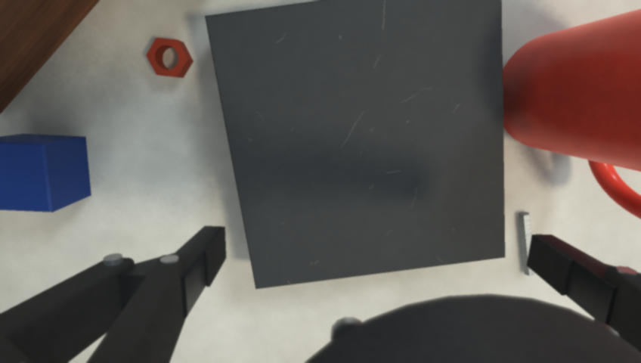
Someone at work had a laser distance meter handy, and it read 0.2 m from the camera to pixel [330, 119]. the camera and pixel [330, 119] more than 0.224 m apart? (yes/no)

No

